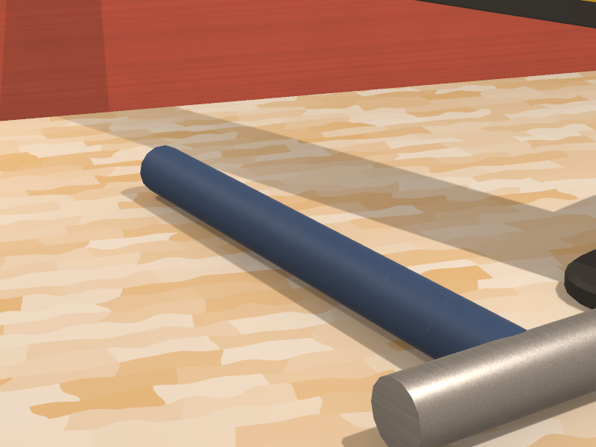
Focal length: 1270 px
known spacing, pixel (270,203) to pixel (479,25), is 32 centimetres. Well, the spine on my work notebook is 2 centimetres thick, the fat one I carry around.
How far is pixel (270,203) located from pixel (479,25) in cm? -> 32 centimetres
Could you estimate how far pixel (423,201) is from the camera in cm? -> about 50 centimetres
